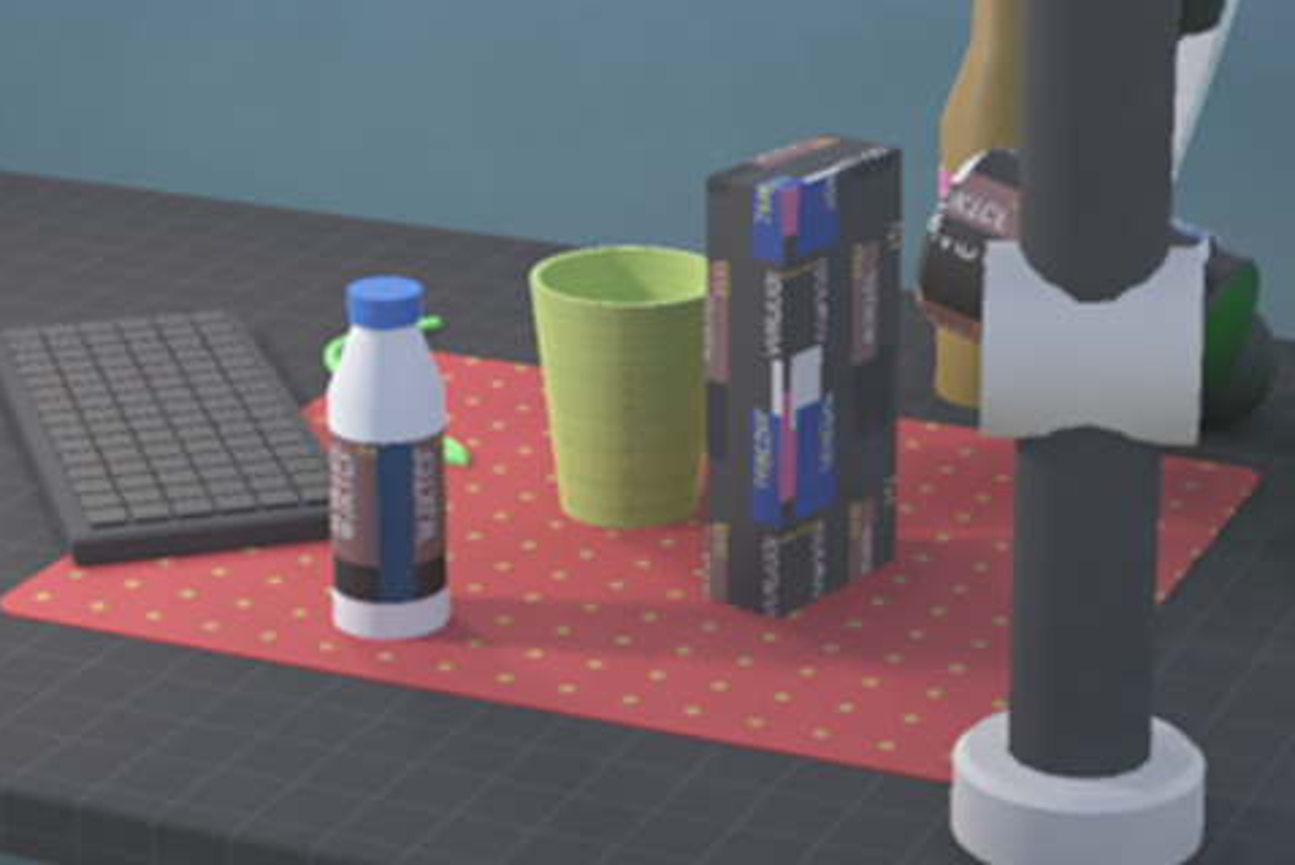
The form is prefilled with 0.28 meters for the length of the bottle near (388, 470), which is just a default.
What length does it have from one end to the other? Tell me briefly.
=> Looks like 0.15 meters.
